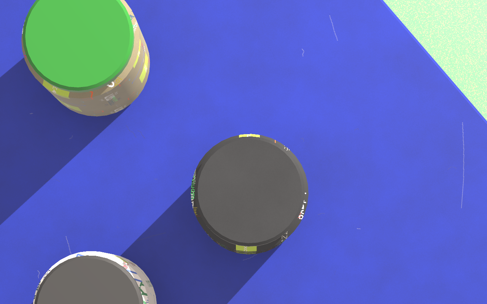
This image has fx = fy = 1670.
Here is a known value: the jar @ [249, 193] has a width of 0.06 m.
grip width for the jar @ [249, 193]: 0.06 m
